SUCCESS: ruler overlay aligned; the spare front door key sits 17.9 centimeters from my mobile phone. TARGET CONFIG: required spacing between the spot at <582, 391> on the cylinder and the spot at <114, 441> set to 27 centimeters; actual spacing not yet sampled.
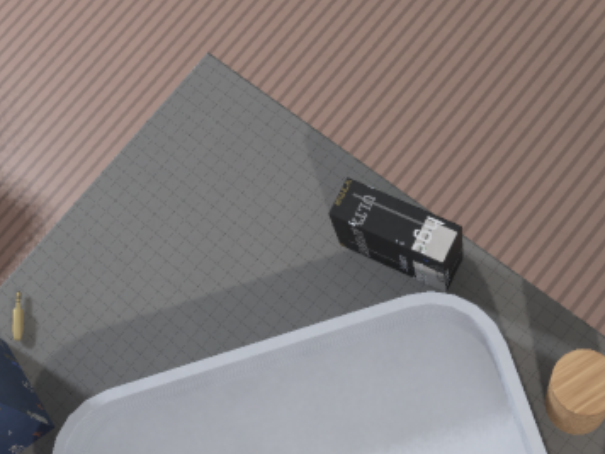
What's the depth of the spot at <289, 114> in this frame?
89.4 centimeters
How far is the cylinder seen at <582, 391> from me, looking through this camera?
71.7 centimeters
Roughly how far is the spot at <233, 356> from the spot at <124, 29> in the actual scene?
129.4 centimeters
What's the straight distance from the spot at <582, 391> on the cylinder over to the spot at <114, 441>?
32.9 centimeters
